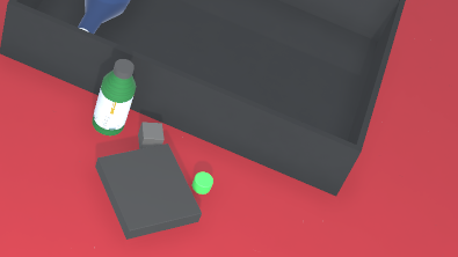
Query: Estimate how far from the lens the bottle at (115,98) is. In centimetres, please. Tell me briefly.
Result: 167 centimetres from the camera.
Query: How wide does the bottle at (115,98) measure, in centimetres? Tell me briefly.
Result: Just about 5 centimetres.
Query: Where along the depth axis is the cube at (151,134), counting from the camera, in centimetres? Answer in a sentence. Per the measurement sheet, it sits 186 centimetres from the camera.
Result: It's 186 centimetres.
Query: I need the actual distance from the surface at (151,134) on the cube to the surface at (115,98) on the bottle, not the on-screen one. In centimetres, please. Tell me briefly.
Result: 10 centimetres
